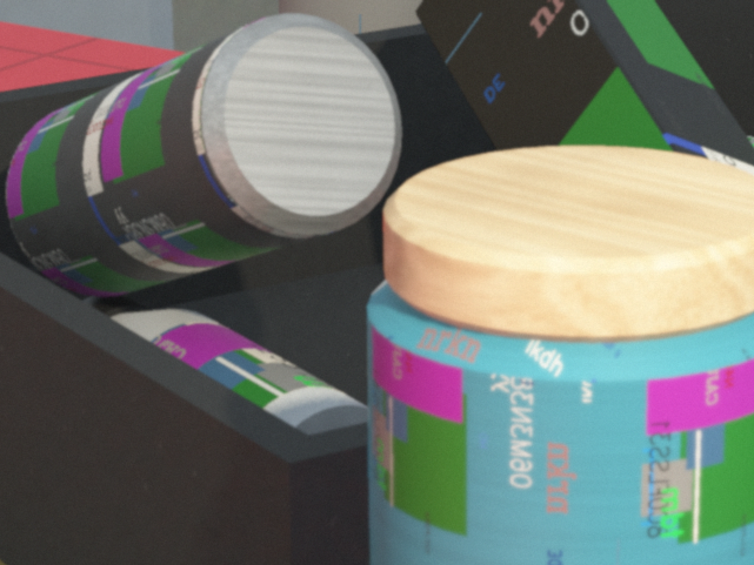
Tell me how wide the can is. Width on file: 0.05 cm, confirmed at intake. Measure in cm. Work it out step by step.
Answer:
0.05 cm can't be right, so I'll go by the picture.
Depth ~ 76.2 cm
Edge pixels: (162, 64), (244, 257)
Apparent size = sqrt((244 - 162)**2 + (257 - 64)**2) = 210 px
Focal length ~ 3130 px
True size = depth * apparent size / focal length = 76.2 * 210 / 3130 = 5.1 cm
